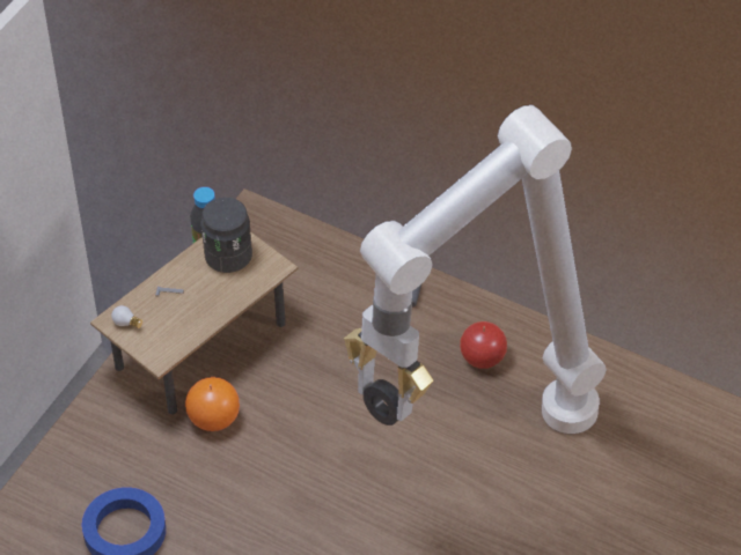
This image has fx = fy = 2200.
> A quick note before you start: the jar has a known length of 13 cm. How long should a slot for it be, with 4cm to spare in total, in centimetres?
17cm.
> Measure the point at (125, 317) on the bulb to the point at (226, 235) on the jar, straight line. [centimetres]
~22cm.
